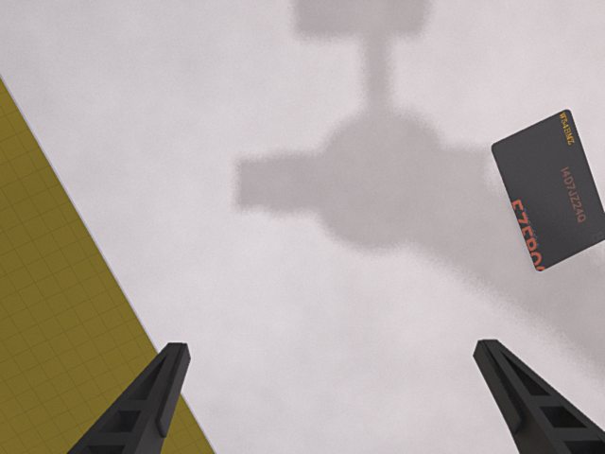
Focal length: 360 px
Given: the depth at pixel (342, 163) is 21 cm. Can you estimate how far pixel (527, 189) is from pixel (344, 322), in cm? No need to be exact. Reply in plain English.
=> The direct distance between pixel (344, 322) and pixel (527, 189) works out to 14 cm.
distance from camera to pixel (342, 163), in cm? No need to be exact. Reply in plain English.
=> Pixel (342, 163) has a depth from the camera of 21 cm.
